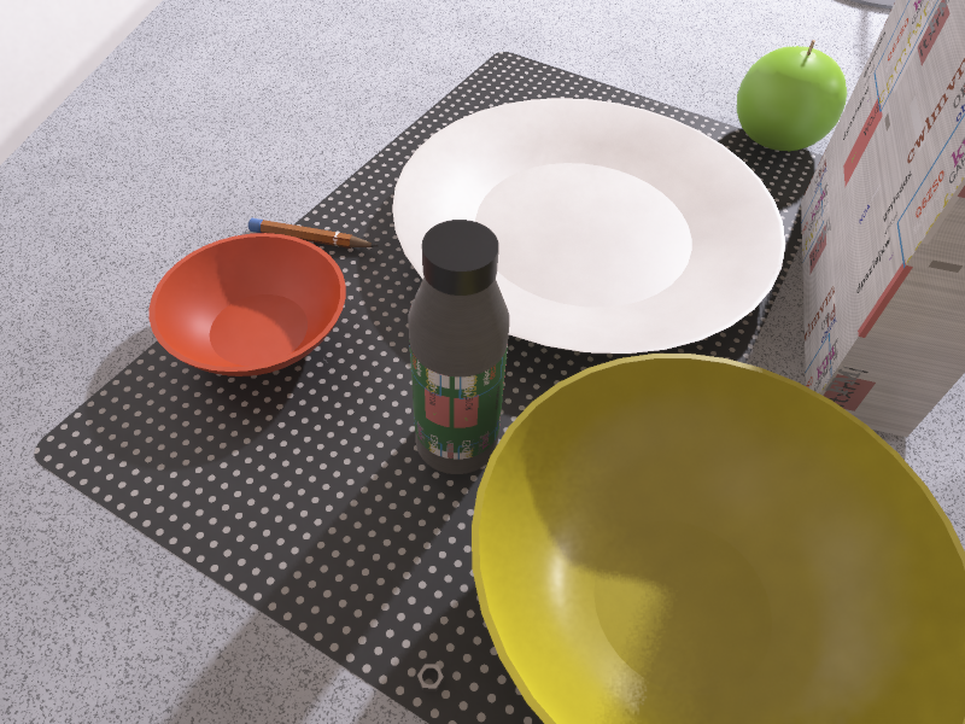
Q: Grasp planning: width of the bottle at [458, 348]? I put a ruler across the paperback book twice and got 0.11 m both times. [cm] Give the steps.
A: Depth: about 31.1 cm
Endpoints: (410, 346), (507, 346)
Apparent size = 507 - 410 = 97 px
Focal length: about 730 px
True size = depth * apparent size / focal length = 31.1 * 97 / 730 = 4.1 cm
